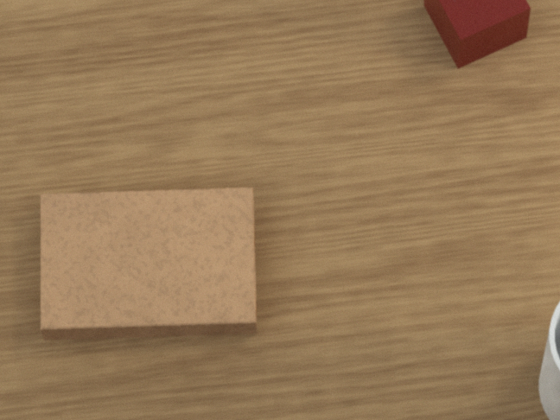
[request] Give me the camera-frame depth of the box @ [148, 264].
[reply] 6.1 feet
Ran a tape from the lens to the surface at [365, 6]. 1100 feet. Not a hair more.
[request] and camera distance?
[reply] That 1100 feet doesn't fit this picture. I'd estimate 6.4 feet.
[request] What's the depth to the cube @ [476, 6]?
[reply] 6.2 feet
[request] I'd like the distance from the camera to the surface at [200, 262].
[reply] 6.1 feet
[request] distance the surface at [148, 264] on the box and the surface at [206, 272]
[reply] 0.1 feet
